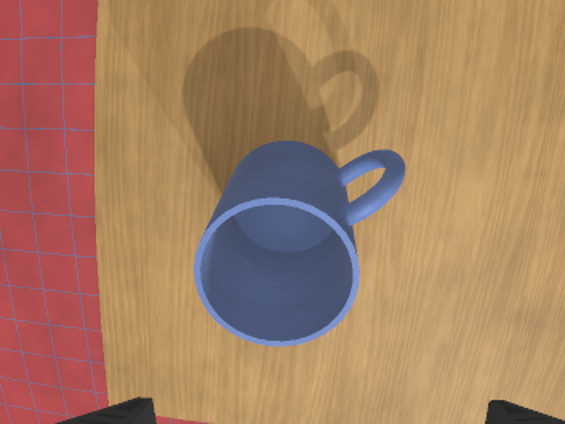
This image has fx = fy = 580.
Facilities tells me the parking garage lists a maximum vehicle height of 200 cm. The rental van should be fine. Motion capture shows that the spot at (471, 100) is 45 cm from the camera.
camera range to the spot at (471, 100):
45 cm
